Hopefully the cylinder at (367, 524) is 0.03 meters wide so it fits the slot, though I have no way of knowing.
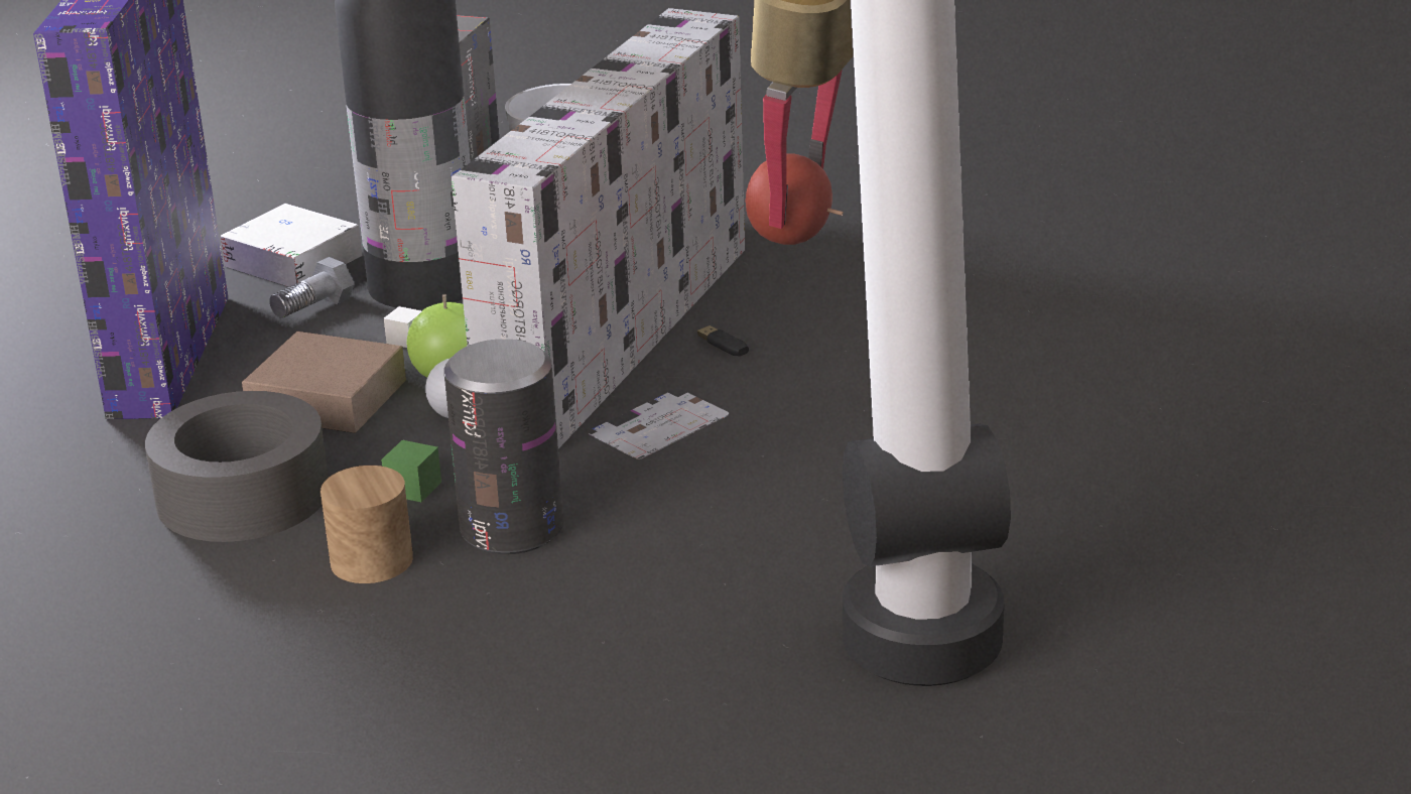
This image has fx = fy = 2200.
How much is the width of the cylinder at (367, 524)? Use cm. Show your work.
Distance: about 134.6 cm
Edge pixels: (326, 529), (408, 519)
Size in pixels = sqrt((408 - 326)^2 + (529 - 519)^2) = 83 px
True size = distance * size in pixels / focal length = 134.6 * 83 / 2200 = 5.1 cm
